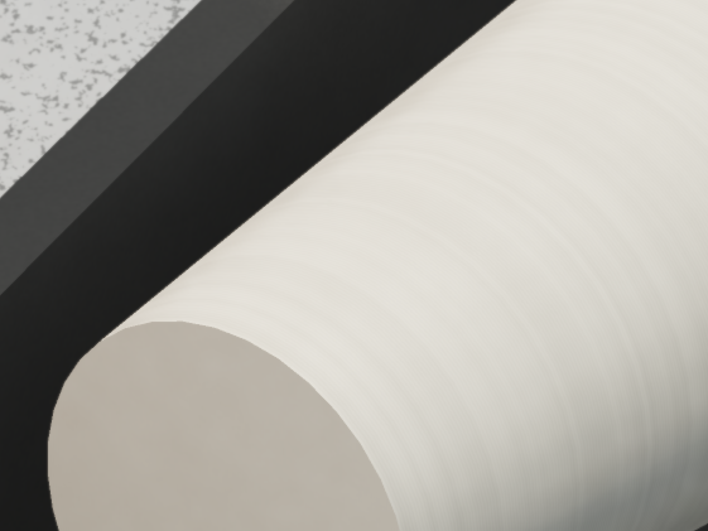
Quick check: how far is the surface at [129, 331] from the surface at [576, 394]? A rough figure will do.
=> 0.05 meters.
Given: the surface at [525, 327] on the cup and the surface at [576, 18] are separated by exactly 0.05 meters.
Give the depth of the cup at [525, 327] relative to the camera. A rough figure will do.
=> 0.5 meters.
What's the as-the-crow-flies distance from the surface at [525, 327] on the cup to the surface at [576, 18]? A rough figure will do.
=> 0.05 meters.
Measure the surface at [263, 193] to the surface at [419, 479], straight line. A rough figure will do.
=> 0.09 meters.
